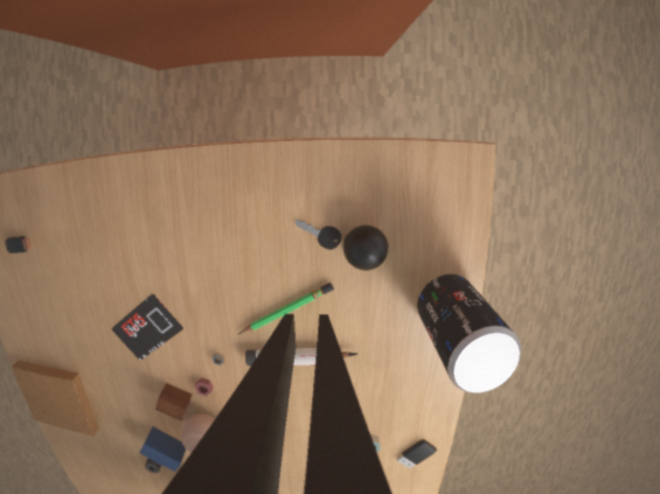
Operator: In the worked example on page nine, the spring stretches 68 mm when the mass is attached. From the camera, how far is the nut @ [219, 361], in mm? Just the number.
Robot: 410
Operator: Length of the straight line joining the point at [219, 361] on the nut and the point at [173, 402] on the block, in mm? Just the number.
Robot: 79
